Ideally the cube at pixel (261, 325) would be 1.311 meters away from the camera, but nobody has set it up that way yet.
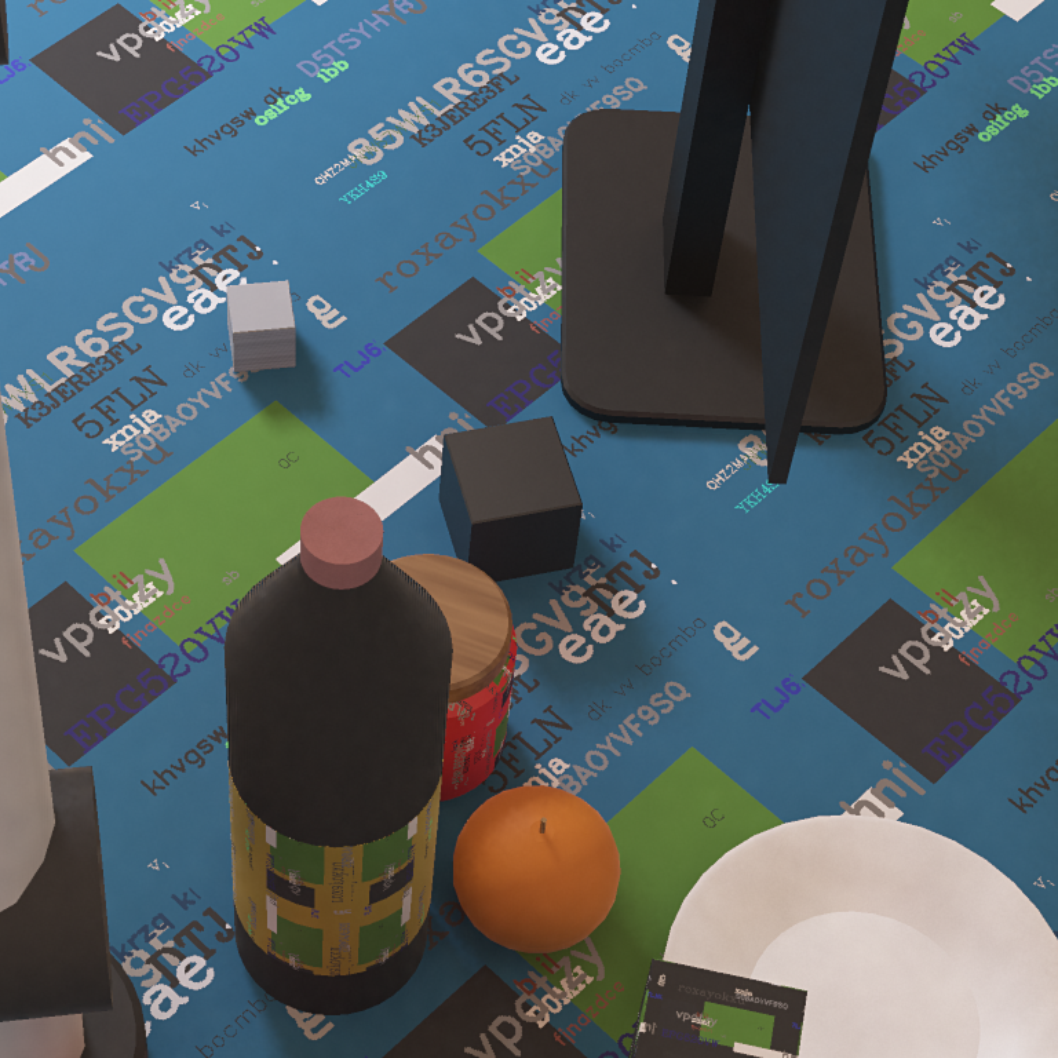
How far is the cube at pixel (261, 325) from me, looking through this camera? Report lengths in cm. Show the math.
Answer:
Actual size ≈ 3.3 cm
Edges: (229, 329), (294, 323)
Size in the image = √((294 - 229)² + (329 - 323)²) = 65 px
Focal length ≈ 2670 px
Distance from the camera = focal length · actual size / size in the image = 2670 · 3.3 / 65 = 135.6 cm
